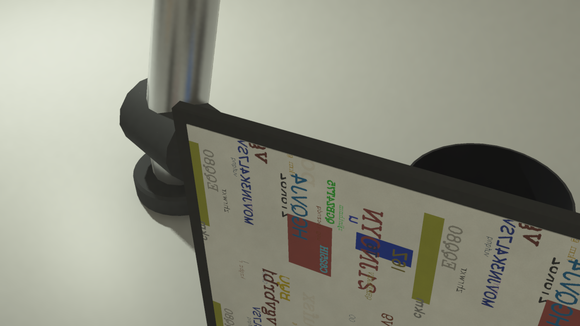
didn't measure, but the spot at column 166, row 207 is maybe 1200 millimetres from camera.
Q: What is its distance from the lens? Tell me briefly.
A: Measured from the camera, the spot at column 166, row 207 is 920 millimetres away.
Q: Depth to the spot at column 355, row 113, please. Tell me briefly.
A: The spot at column 355, row 113 is at a depth of 1116 millimetres.
